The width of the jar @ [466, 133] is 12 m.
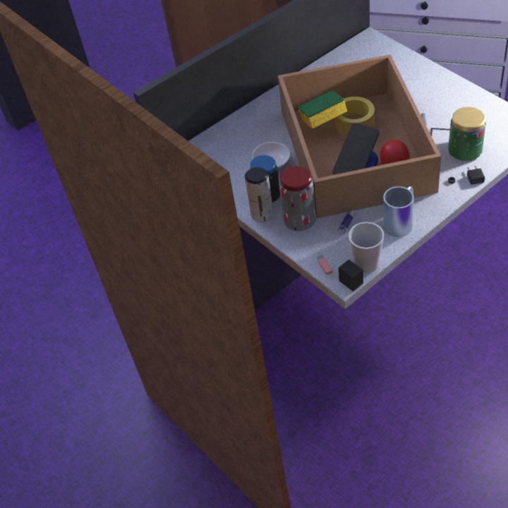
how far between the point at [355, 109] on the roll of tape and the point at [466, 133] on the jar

0.33 m

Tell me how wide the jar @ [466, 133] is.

That 12 m doesn't fit this picture. I'd estimate 0.08 m.

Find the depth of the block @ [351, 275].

1.78 m

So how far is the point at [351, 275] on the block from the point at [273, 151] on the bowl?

0.48 m

